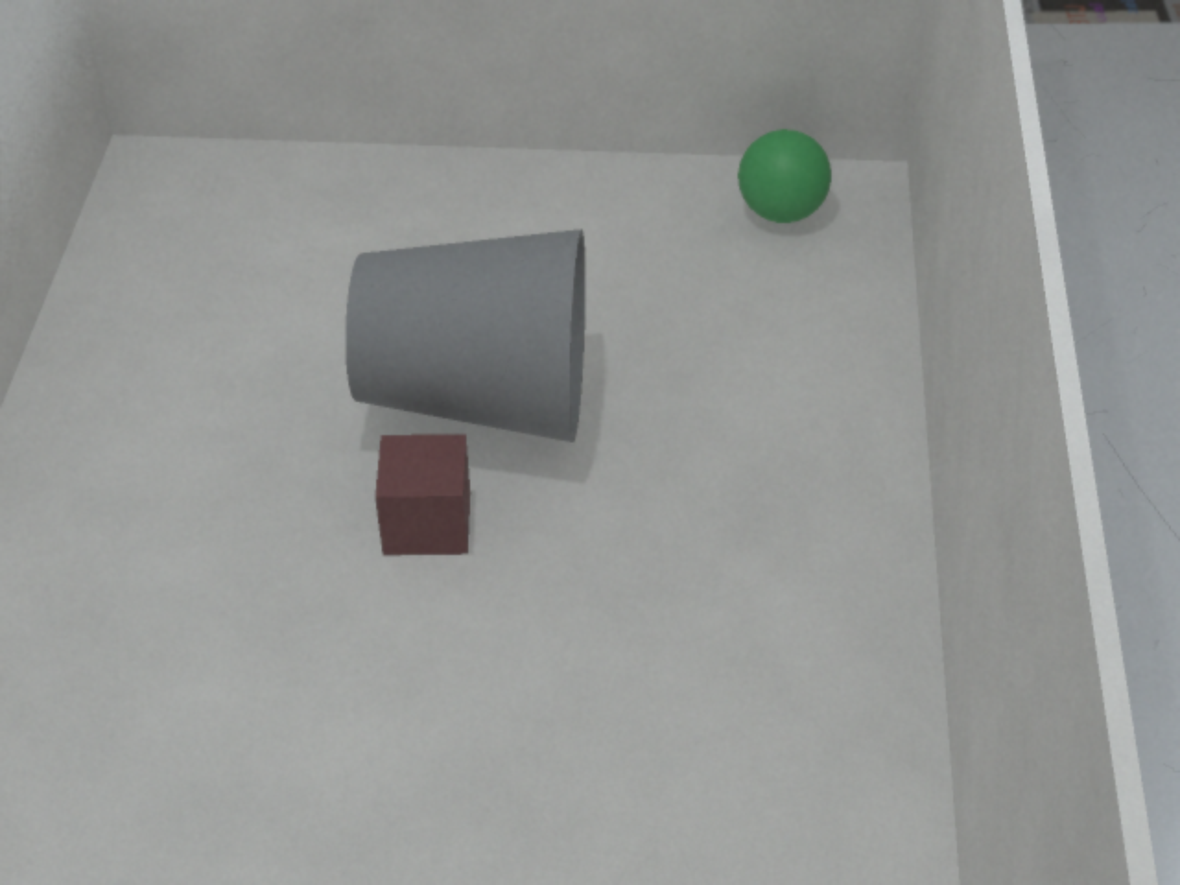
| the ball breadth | 4.2 cm |
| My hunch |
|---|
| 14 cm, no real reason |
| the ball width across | 4.2 cm |
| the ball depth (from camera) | 87.1 cm |
